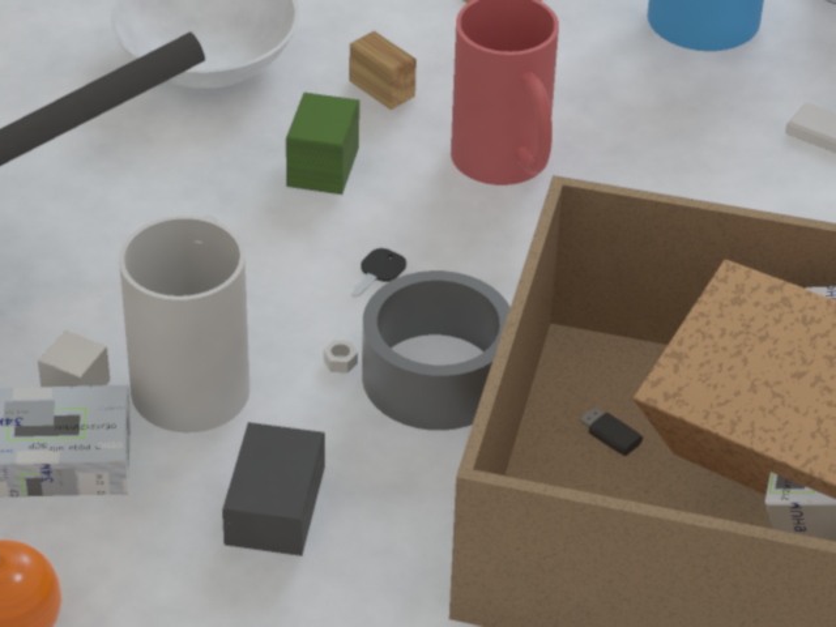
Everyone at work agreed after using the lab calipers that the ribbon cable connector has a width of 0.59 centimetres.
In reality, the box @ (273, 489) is 5 centimetres wide.
